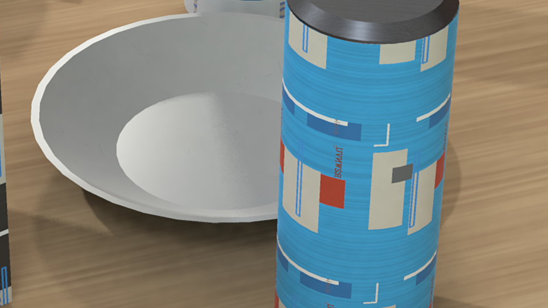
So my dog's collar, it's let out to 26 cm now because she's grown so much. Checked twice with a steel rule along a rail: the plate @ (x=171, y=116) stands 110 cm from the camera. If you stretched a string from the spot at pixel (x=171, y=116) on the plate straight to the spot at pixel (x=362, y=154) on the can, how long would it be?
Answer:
23.9 cm
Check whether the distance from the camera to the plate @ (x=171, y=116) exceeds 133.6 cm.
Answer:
Nope
